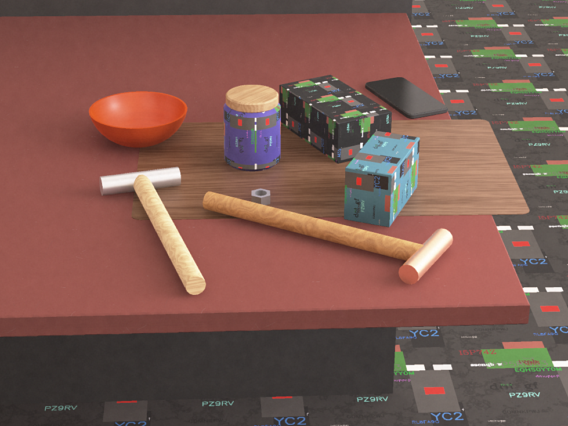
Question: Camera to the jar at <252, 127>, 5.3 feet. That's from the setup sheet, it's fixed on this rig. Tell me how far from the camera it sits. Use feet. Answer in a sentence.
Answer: The depth is 5.3 feet.

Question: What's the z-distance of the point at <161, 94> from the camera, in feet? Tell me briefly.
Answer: 5.8 feet.

